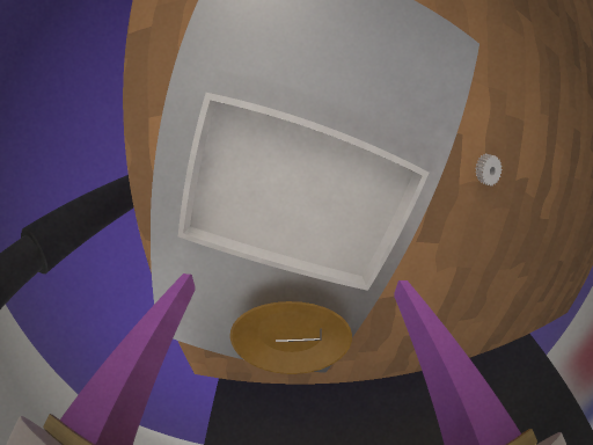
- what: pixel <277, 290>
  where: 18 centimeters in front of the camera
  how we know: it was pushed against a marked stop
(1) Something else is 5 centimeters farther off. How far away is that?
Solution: 23 centimeters
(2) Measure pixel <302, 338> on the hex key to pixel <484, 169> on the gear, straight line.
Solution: 21 centimeters
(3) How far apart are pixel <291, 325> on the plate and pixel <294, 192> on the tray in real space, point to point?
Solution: 12 centimeters
